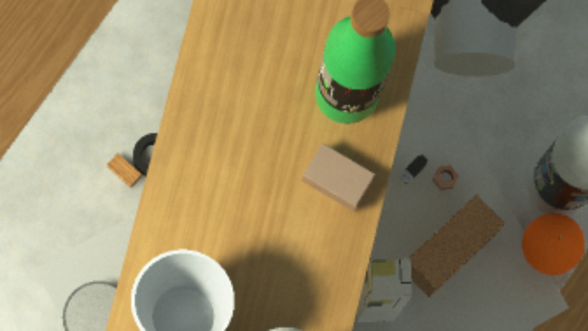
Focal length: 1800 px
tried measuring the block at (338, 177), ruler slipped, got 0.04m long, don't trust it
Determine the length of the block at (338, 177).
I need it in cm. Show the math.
Distance ~ 163.8 cm
Edges: (312, 162), (365, 193)
Apparent span = sqrt((365 - 312)**2 + (193 - 162)**2) = 61 px
Actual span = distance * apparent span / focal length = 163.8 * 61 / 1800 = 5.6 cm
